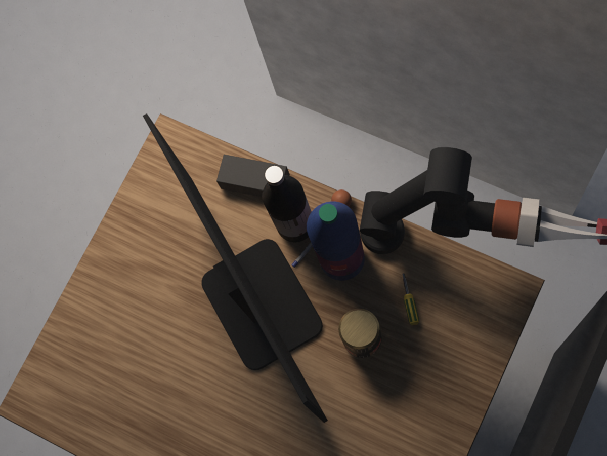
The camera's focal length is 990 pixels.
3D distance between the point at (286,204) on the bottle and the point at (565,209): 1.06 metres.
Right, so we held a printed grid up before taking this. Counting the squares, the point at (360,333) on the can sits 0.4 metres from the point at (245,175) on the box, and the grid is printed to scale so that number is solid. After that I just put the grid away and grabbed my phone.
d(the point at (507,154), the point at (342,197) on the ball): 0.63 metres.
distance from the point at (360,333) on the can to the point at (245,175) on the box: 0.4 metres.
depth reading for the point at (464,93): 2.16 metres.
